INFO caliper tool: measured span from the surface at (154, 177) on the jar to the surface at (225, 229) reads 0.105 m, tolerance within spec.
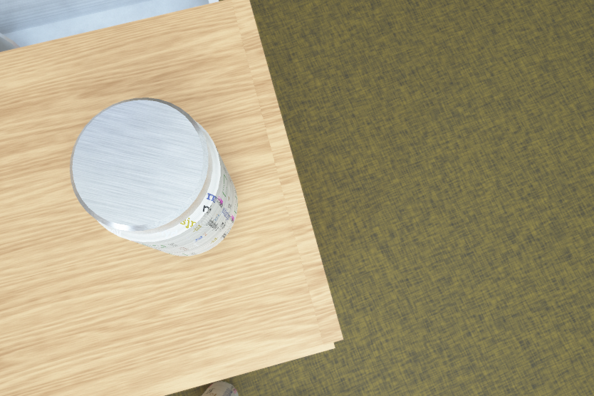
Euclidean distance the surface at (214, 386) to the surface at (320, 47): 0.701 m.
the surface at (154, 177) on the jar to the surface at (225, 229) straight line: 0.105 m.
